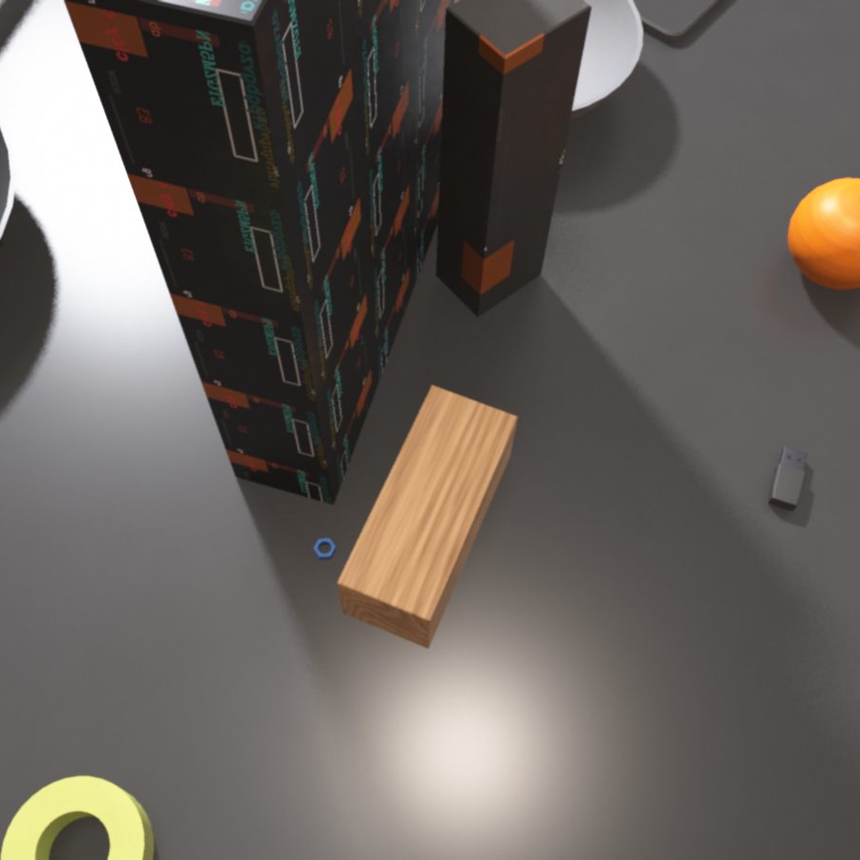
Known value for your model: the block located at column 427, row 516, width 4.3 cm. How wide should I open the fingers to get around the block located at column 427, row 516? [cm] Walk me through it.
Physical span = 4.3 cm (given)
There's nothing to calculate: the width is 4.3 cm.
